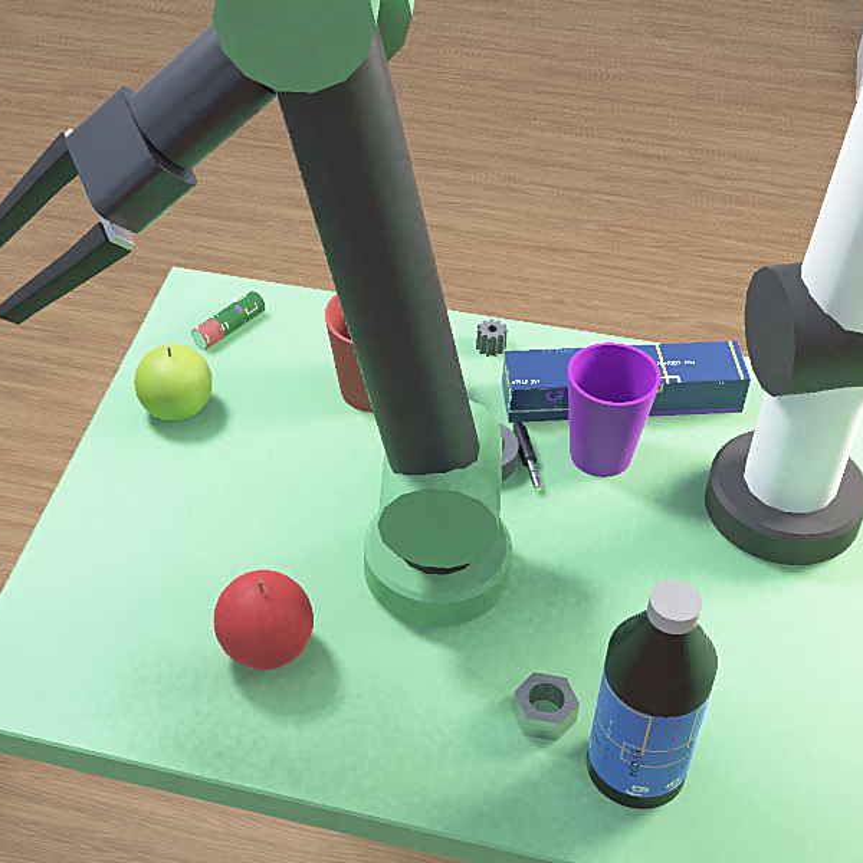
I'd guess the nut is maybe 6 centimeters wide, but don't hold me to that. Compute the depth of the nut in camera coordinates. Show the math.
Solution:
Physical size ≈ 4.4 cm
Edges: (512, 700), (577, 712)
Size in pixels = √((577 - 512)² + (712 - 700)²) = 66 px
Focal length ≈ 1480 px
Distance from the camera = focal length · physical size / size in pixels = 1480 · 4.4 / 66 = 98.7 cm
